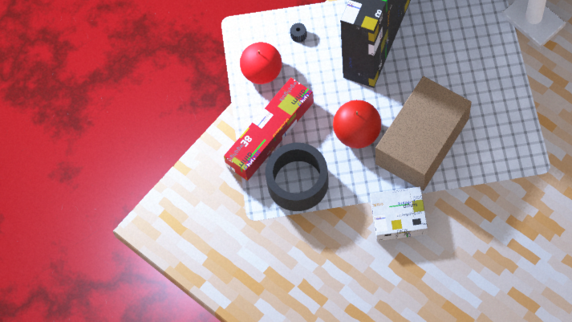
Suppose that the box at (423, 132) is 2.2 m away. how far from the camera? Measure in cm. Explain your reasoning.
Depth ≈ 220.0 cm, as given
There's nothing to calculate: the depth is 220.0 cm.
